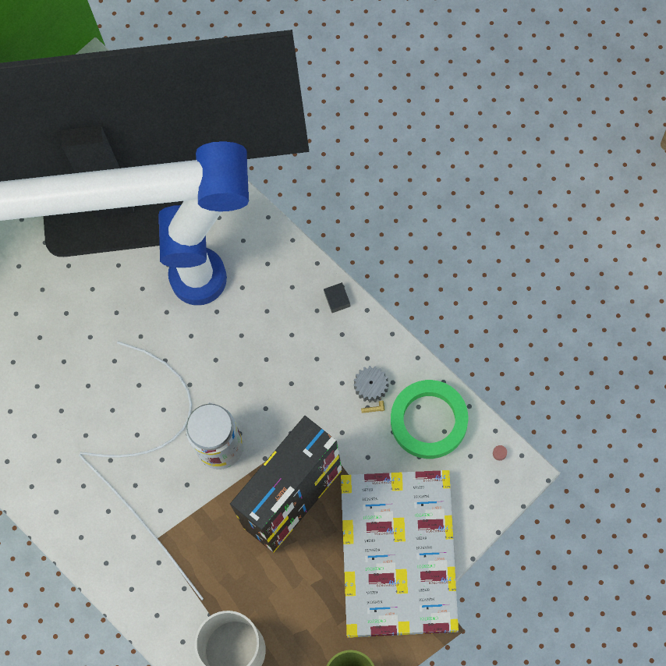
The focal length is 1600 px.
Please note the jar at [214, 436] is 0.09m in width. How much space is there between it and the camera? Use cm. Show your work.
Physical span ≈ 9.0 cm (as stated)
Opposite edges: (193, 447), (236, 425)
Span in the image = √((236 - 193)² + (447 - 425)²) = 48 px
Distance = focal length × physical span / span in the image = 1600 × 9.0 / 48 = 300.0 cm
